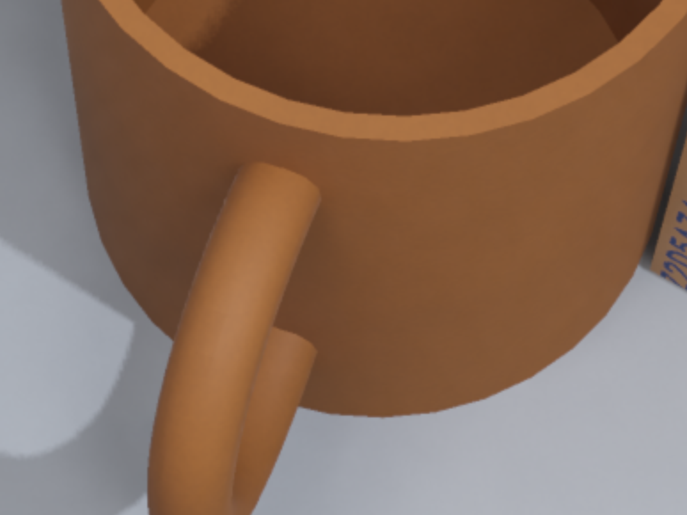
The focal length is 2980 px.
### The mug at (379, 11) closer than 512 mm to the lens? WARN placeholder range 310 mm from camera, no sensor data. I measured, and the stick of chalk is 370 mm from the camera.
Yep.

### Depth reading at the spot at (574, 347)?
About 404 mm.

